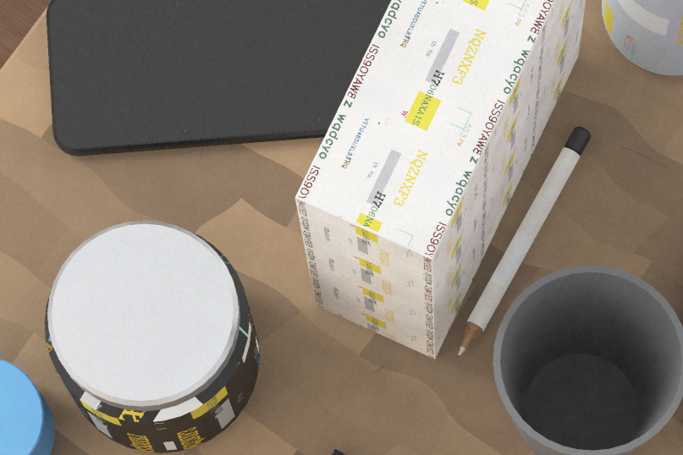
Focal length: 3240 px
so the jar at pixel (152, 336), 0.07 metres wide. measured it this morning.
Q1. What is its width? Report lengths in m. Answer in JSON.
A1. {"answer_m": 0.07}

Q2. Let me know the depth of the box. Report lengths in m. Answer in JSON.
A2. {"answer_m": 1.05}

